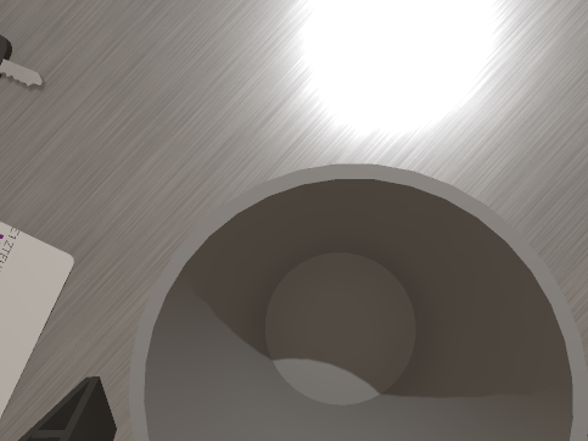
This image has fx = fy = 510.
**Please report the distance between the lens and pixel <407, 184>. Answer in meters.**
0.098 metres

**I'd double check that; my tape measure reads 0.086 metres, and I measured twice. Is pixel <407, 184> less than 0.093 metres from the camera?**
Yes

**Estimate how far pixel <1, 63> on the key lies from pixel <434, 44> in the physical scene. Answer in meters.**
0.149 metres

